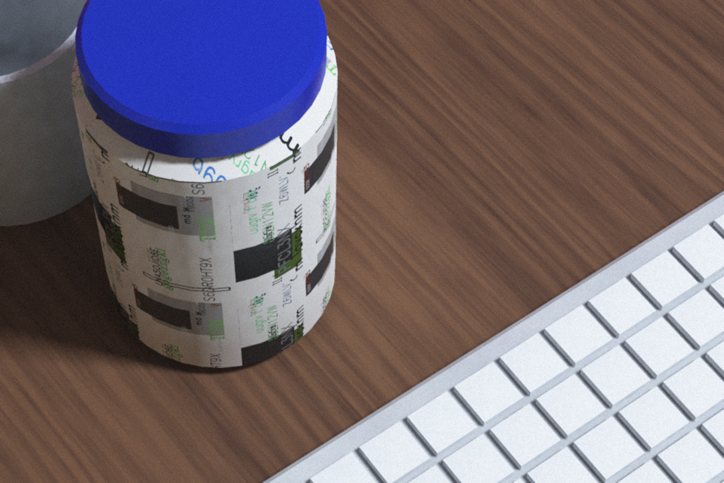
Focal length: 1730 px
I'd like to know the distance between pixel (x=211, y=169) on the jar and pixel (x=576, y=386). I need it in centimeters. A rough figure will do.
15 cm
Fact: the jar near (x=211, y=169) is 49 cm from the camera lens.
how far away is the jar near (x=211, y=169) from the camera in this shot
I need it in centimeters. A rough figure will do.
49 cm
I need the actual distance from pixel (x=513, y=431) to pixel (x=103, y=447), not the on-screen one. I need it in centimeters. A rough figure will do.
13 cm
